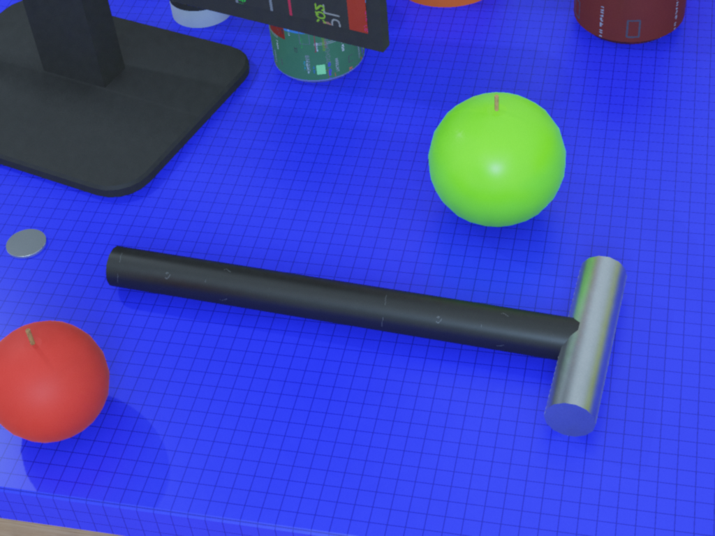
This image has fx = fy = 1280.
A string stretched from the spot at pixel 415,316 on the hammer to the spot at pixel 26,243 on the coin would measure 264 millimeters.
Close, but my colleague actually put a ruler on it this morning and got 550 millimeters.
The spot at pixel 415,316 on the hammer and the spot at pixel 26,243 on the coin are 550 millimeters apart.
